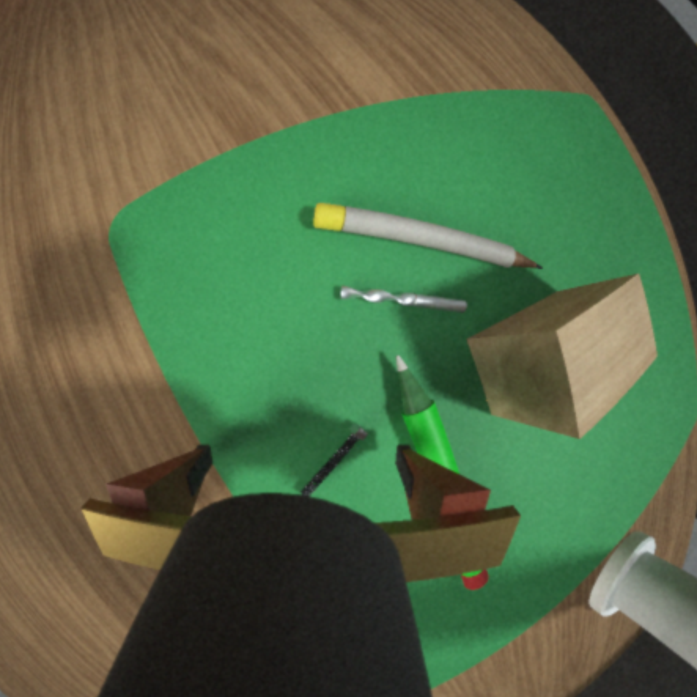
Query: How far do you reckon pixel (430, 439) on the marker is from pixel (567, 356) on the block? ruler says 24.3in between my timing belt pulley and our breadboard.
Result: about 2.5in
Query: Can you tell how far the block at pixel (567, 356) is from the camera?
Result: about 3.6in
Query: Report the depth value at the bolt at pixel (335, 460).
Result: about 5.1in
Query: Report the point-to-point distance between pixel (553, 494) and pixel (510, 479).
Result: about 1.8in
